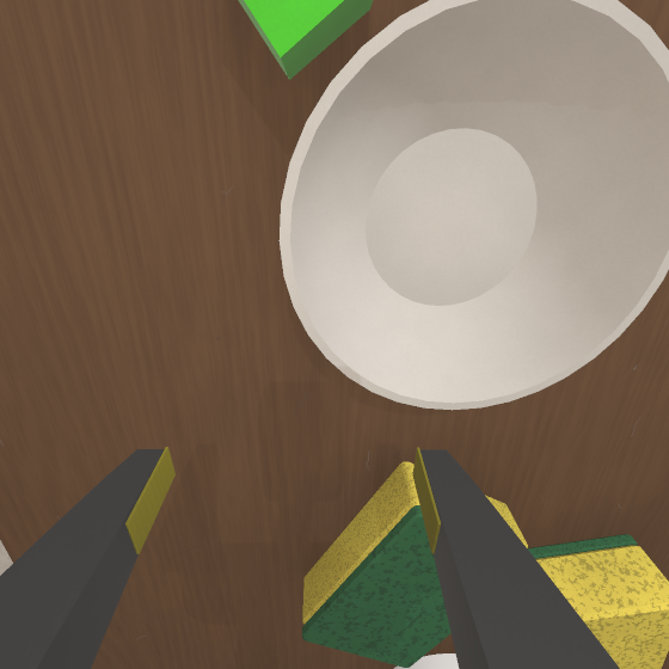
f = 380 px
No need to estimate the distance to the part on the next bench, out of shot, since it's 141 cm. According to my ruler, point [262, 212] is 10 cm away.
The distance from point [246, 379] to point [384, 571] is 8 cm.
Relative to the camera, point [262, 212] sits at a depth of 10 cm.
